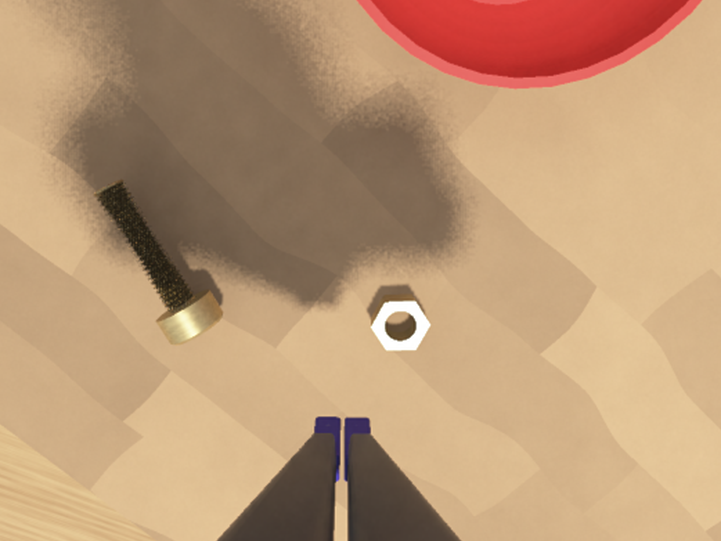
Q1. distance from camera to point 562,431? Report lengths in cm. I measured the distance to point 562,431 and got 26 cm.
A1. 26 cm, going by the figure you gave.

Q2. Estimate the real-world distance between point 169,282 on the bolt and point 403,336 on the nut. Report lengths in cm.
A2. I get 9.9 cm.

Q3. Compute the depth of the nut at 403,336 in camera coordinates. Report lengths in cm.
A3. Depth: 24 cm.

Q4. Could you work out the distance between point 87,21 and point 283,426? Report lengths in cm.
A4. 18.6 cm

